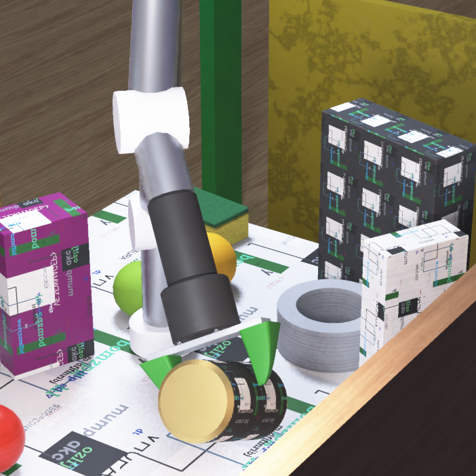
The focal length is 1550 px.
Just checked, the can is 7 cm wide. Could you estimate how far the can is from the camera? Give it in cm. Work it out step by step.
Real span = 7.0 cm (your figure)
Opposite edges: (222, 361), (222, 441)
Apparent span = 441 - 361 = 80 px
Depth = focal length × real span / apparent span = 1550 × 7.0 / 80 = 135.6 cm
